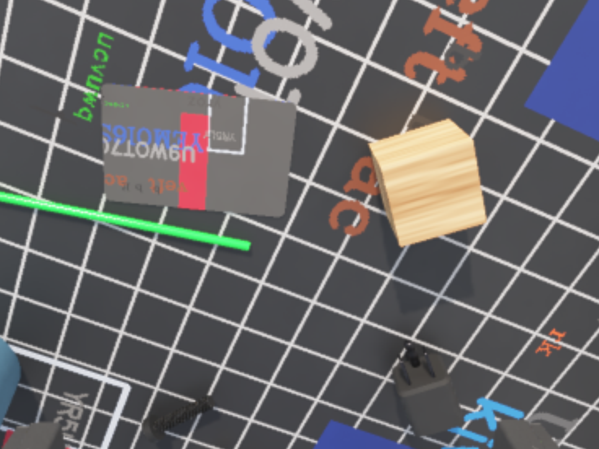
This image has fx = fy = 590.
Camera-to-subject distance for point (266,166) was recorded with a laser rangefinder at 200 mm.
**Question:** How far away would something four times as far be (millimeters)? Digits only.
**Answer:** 800

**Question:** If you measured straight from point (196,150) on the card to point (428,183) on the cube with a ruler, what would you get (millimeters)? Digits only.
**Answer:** 76

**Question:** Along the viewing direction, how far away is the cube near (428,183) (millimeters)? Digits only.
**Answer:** 177

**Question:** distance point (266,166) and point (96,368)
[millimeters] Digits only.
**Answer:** 110

